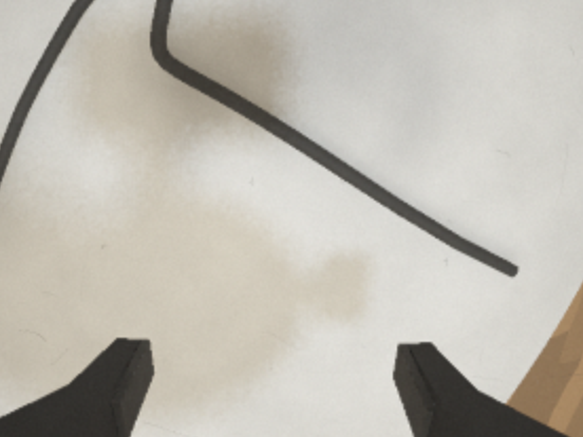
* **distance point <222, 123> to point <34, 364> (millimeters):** 144
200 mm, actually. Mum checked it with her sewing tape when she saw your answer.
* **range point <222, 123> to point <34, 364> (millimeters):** 200
